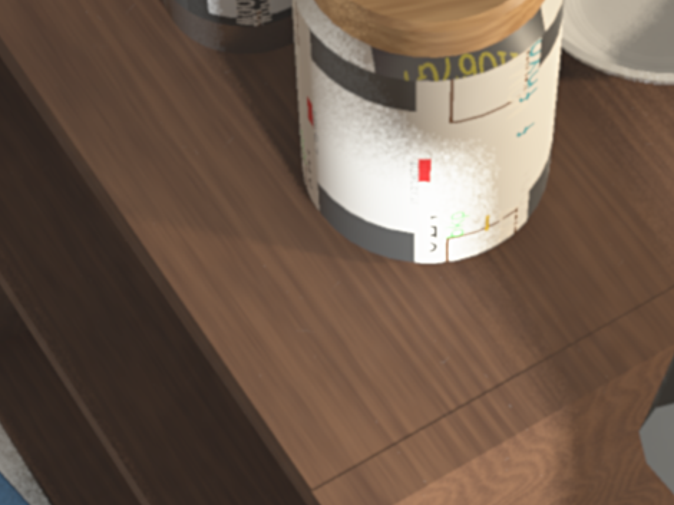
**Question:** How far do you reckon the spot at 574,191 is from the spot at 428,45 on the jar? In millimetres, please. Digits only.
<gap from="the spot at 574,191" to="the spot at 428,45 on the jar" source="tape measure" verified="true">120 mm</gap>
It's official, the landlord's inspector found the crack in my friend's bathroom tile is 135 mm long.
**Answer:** 120

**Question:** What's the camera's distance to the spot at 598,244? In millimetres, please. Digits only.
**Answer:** 711

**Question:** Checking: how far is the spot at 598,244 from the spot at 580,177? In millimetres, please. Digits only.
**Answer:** 25

